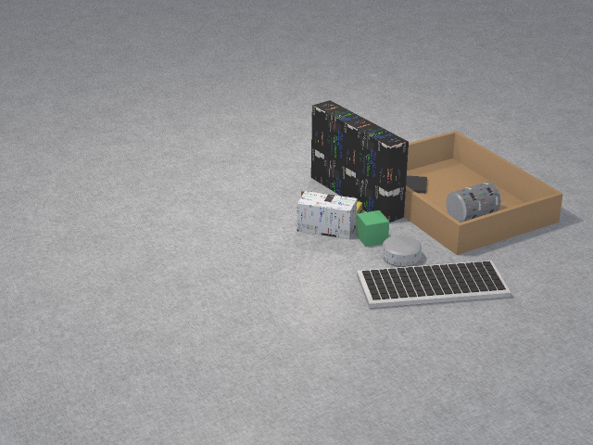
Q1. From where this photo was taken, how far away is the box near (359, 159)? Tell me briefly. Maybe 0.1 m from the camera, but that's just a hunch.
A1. The box near (359, 159) sits 2.64 m from the camera.

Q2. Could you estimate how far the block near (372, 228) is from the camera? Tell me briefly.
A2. The block near (372, 228) sits 2.52 m from the camera.

